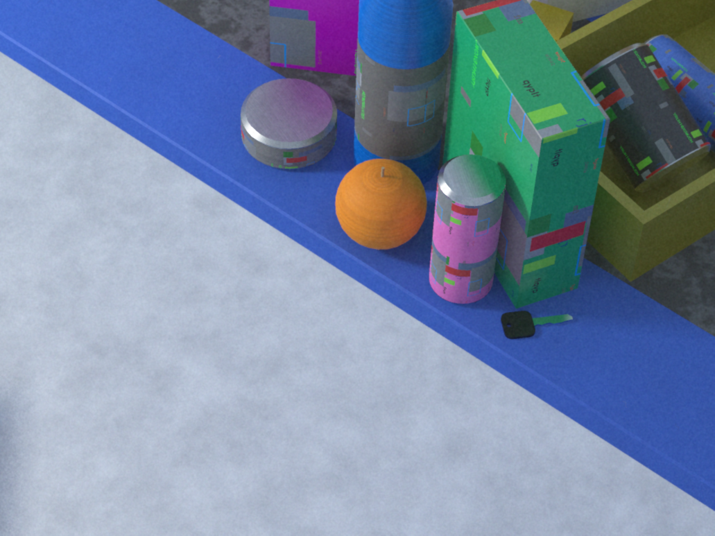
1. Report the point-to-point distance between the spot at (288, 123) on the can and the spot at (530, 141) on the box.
It's about 0.29 m.
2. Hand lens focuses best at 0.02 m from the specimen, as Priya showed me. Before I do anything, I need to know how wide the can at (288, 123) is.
Probably around 0.08 m.
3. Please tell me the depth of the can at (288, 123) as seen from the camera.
Maybe 1.6 m.
